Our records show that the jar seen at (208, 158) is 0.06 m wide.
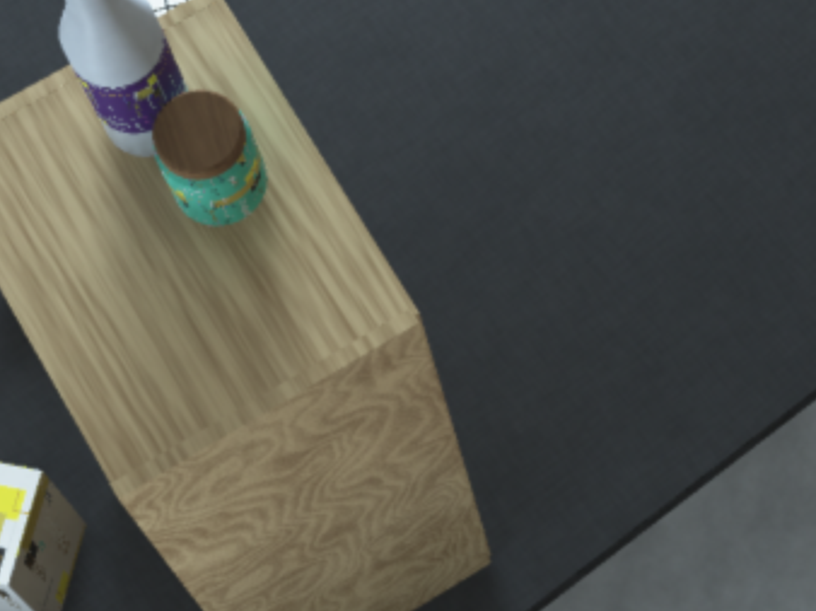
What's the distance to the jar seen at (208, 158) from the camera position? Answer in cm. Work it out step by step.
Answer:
Physical size = 6.0 cm (as stated)
Opposite edges: (168, 178), (252, 136)
Size in the image = √((252 − 168)² + (178 − 136)²) = 94 px
Focal length ≈ 2770 px
Depth = focal length × physical size / size in the image = 2770 × 6.0 / 94 = 176.8 cm
